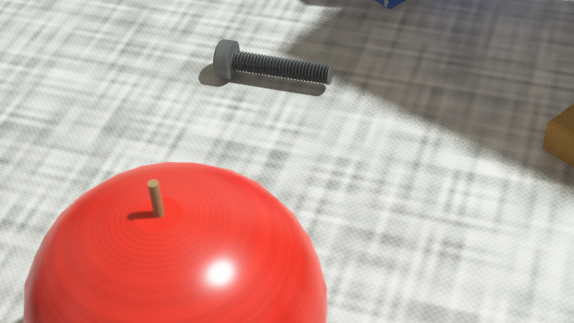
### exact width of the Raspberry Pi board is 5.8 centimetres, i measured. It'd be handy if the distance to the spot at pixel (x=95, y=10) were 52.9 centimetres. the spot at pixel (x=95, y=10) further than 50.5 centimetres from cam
No

